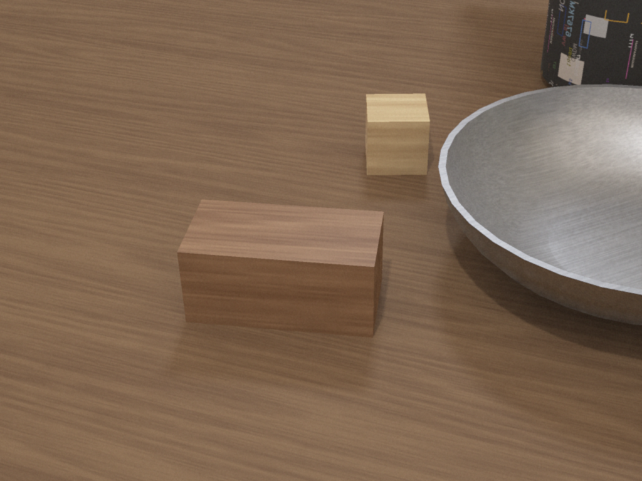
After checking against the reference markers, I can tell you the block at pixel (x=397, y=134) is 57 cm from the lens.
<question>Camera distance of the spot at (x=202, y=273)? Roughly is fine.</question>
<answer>45 cm</answer>
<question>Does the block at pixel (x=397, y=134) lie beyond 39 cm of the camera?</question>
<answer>yes</answer>
